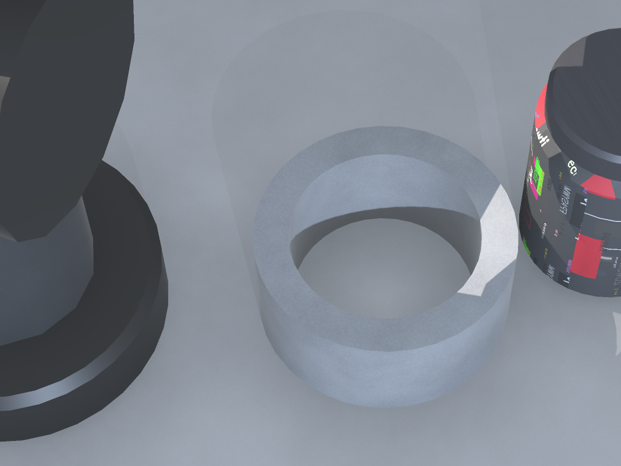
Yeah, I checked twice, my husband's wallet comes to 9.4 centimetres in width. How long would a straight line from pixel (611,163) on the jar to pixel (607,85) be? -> 3.4 centimetres.
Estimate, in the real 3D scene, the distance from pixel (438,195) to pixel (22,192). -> 21.1 centimetres.
